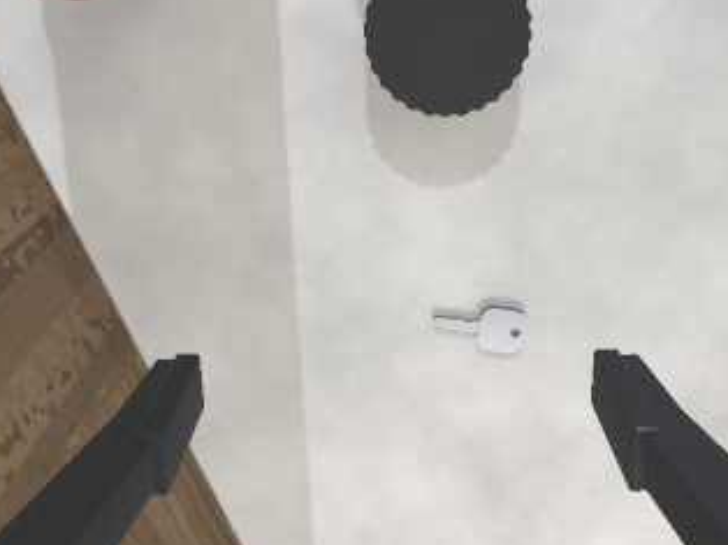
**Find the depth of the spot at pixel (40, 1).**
31.1 centimeters

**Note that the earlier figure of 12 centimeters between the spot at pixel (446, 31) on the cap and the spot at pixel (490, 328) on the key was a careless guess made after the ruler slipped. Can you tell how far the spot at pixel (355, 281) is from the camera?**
35.2 centimeters

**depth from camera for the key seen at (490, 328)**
35.5 centimeters

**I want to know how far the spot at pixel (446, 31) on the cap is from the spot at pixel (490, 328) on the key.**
12.7 centimeters

